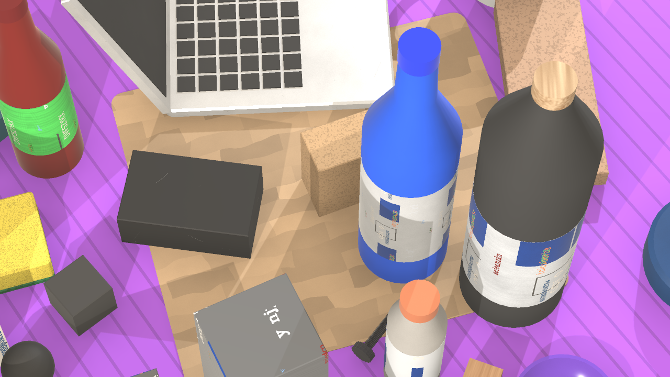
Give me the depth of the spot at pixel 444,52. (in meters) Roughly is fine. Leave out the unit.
1.5
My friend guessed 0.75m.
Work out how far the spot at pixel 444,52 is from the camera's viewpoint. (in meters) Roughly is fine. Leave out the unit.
1.5
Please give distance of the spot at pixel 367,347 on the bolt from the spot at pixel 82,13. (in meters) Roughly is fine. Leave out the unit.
0.35
